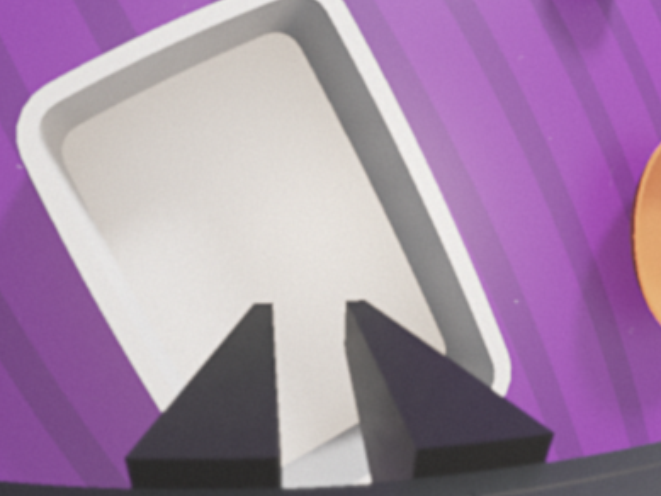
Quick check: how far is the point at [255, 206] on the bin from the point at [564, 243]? ~180 mm.
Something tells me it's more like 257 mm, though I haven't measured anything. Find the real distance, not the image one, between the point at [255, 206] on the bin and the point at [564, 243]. ~180 mm.
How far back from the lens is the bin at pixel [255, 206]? ~250 mm.
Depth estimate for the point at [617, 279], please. ~318 mm.
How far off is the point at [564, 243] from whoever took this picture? ~304 mm.
